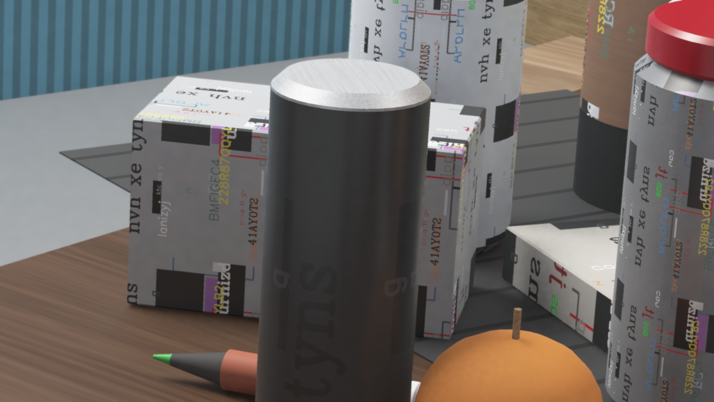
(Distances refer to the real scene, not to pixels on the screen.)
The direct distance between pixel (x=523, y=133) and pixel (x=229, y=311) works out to 32 cm.
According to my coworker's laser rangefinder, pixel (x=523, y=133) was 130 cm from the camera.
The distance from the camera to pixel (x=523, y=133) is 130 cm.
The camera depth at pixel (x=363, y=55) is 109 cm.
